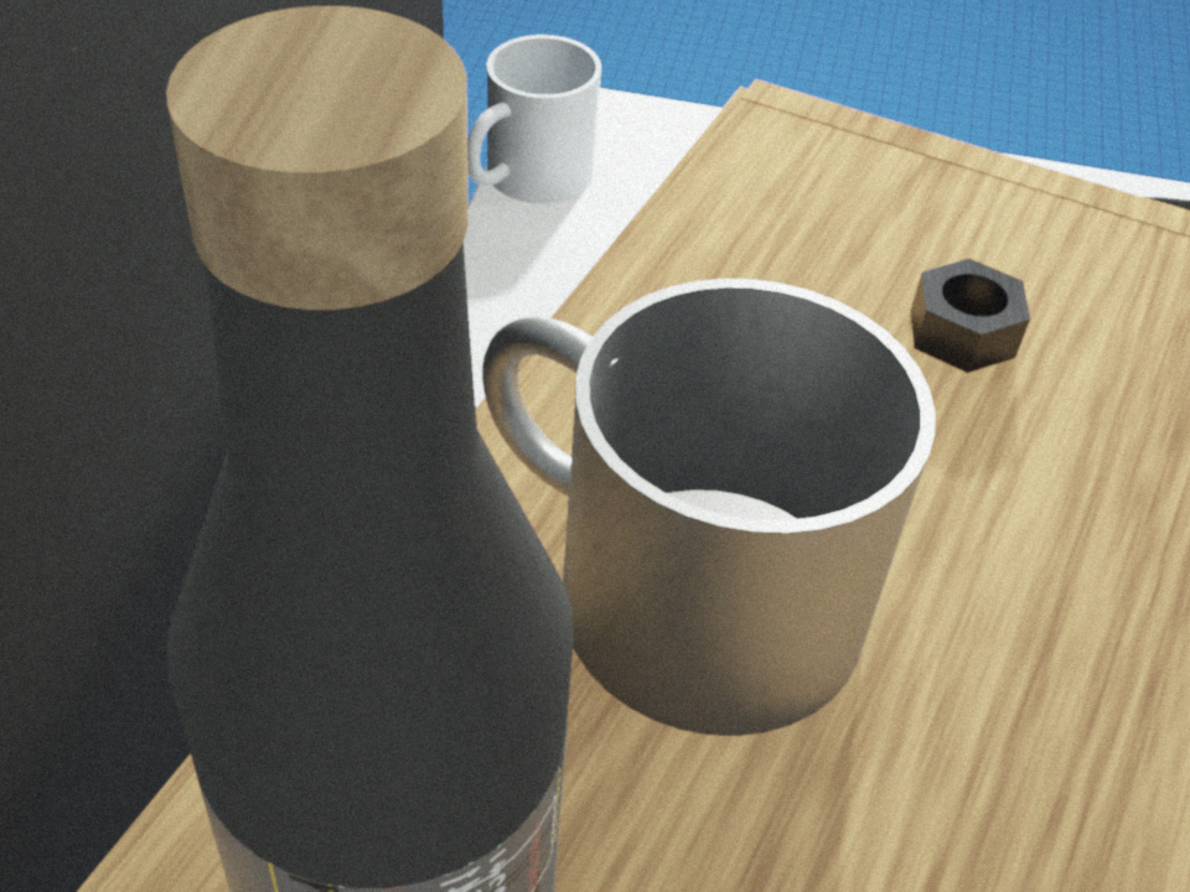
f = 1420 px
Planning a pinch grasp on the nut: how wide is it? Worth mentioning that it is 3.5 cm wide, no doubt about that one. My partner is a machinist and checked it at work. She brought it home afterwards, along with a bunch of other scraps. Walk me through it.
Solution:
Actual span ≈ 3.5 cm (as stated)
There's nothing to calculate: the width is 3.5 cm.
